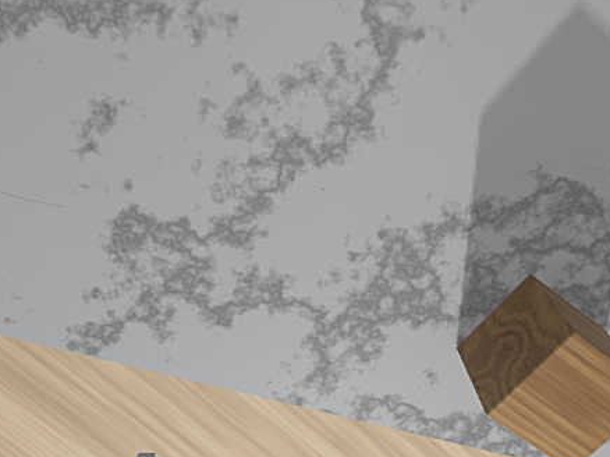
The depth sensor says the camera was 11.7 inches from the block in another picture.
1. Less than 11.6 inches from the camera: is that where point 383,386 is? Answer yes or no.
yes
